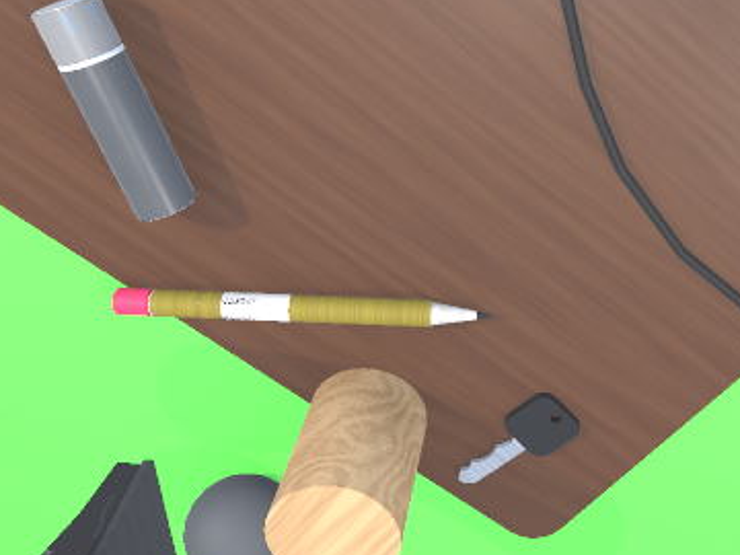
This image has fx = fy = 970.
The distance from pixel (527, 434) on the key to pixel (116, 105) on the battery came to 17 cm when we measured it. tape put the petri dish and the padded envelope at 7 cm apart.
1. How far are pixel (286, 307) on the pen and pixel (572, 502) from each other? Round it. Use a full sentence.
The vector from pixel (286, 307) on the pen to pixel (572, 502) has a length of 13 cm.
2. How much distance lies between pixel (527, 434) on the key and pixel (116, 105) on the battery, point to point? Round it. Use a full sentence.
As the crow flies, pixel (527, 434) on the key to pixel (116, 105) on the battery is 17 cm.
